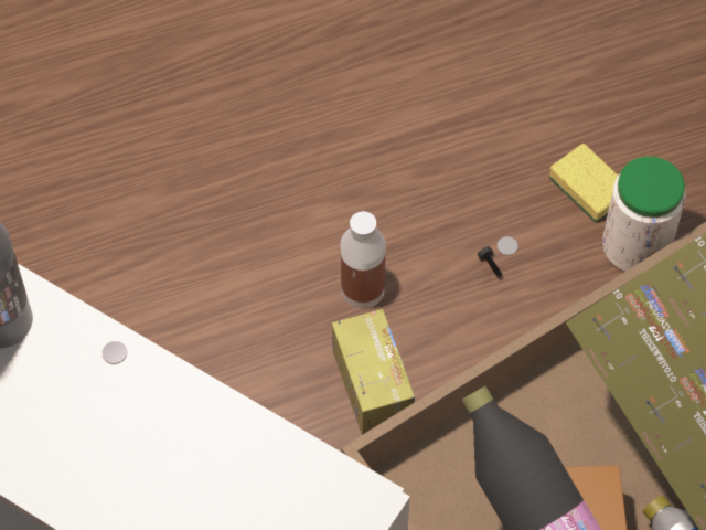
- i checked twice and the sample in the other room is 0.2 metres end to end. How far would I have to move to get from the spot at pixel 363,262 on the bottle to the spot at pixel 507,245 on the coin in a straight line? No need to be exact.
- 0.2 metres
